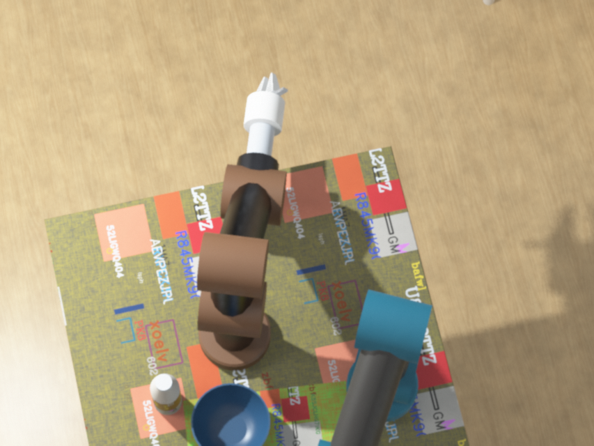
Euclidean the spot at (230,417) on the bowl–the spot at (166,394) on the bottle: 16 cm
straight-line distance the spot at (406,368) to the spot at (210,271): 40 cm
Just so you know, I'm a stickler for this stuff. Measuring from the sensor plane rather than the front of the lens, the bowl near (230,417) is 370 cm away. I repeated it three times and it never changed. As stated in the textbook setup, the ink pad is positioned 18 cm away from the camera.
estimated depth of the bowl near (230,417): 370 cm
